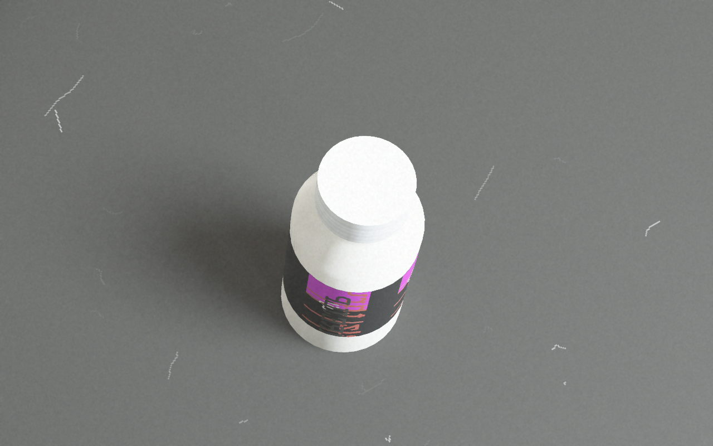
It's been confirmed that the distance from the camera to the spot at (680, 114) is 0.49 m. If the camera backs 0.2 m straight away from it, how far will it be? Going by the figure you gave, it's 0.69 m.
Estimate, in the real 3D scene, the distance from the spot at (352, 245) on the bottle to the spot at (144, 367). The direct distance between the spot at (352, 245) on the bottle and the spot at (144, 367) works out to 0.078 m.
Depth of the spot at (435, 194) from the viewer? Along the camera's viewing axis, the spot at (435, 194) is 0.472 m out.
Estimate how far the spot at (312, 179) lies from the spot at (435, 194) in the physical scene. Going straight from the spot at (435, 194) to the spot at (312, 179) covers 0.07 m.
